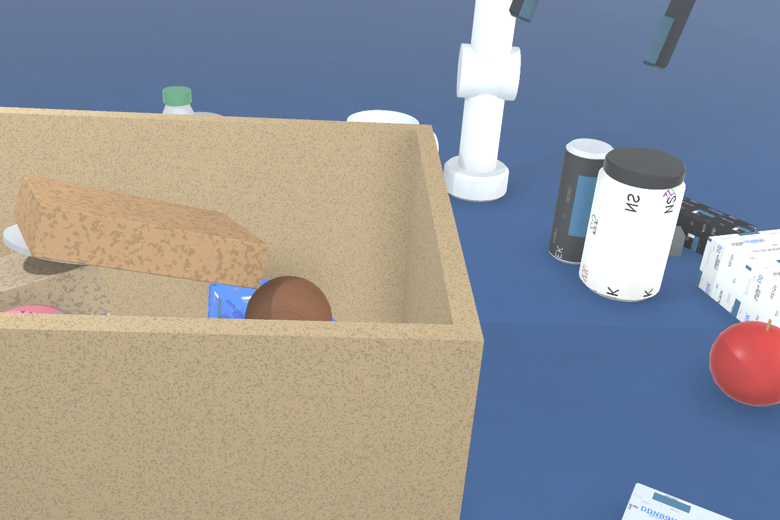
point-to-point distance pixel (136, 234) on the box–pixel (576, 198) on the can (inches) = 21.1
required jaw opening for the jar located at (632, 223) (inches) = 3.3
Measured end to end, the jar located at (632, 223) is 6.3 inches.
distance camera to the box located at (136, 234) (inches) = 18.7
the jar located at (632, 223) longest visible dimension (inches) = 6.3
